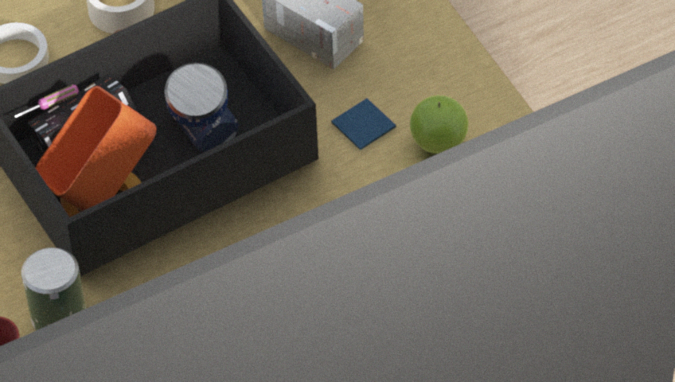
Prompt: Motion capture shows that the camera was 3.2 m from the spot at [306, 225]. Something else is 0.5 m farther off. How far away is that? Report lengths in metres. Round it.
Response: 3.7 m

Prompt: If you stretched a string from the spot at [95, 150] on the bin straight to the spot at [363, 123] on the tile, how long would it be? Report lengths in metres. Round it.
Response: About 0.5 m

